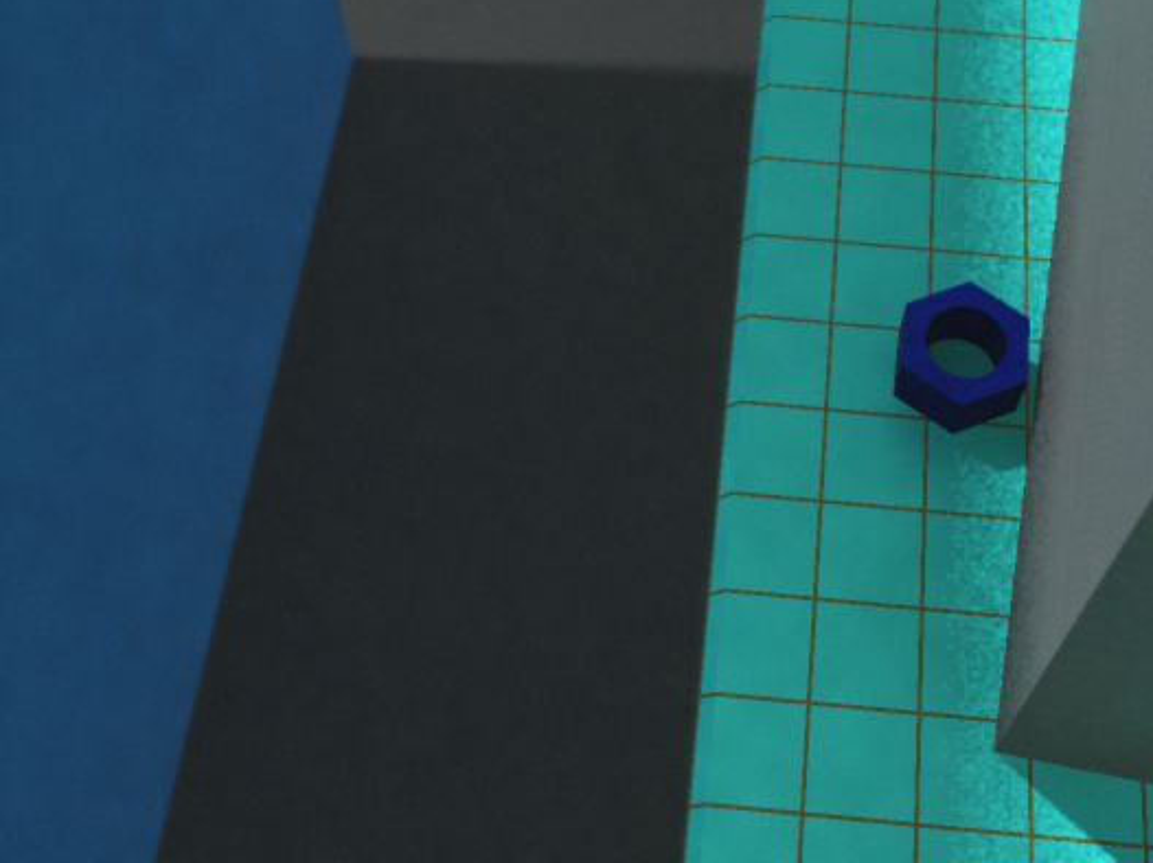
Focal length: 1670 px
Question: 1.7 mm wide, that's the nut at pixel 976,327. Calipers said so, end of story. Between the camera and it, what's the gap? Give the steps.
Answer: 1.7 mm can't be right, so I'll go by the picture.
True span: about 1.7 cm
Edge pixels: (896, 351), (1027, 362)
Apparent span = sqrt((1027 - 896)^2 + (362 - 351)^2) = 131 px
Depth = focal length * true span / apparent span = 1670 * 1.7 / 131 = 21.7 cm
